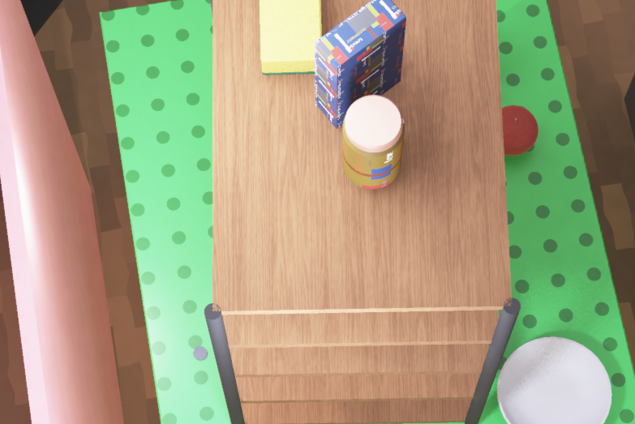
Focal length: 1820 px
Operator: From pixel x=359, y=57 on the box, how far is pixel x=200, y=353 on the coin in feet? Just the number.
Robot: 2.6
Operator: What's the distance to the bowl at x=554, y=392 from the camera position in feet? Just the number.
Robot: 8.2
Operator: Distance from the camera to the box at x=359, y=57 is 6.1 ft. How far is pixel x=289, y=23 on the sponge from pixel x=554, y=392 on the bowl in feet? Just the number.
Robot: 2.5
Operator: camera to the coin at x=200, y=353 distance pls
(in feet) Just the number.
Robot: 8.3
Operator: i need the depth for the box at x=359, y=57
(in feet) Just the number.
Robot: 6.1
